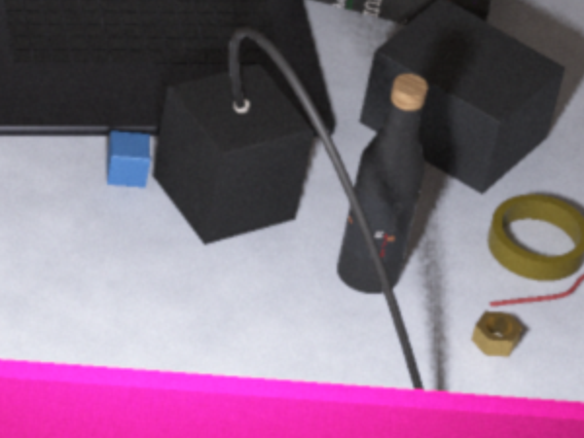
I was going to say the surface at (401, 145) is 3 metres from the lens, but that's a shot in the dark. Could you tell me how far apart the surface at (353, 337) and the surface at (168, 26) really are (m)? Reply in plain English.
Measured point to point, the surface at (353, 337) and the surface at (168, 26) are 0.4 metres apart.
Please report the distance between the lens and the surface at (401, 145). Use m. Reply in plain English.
Measured from the camera, the surface at (401, 145) is 3.8 metres away.
